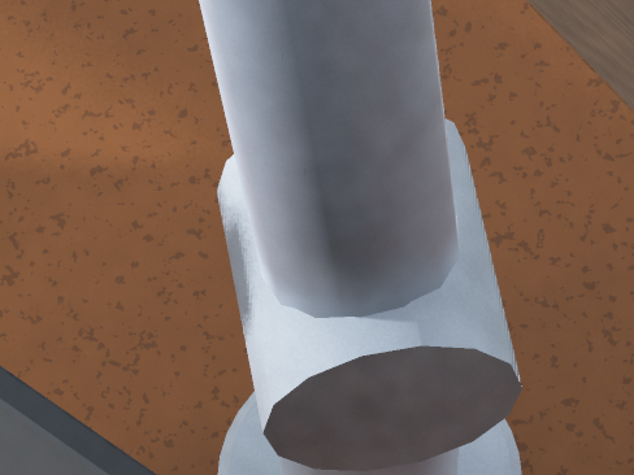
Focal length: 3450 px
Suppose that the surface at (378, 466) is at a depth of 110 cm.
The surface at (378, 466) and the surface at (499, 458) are 11.7 cm apart.
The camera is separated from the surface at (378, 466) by 110 cm.
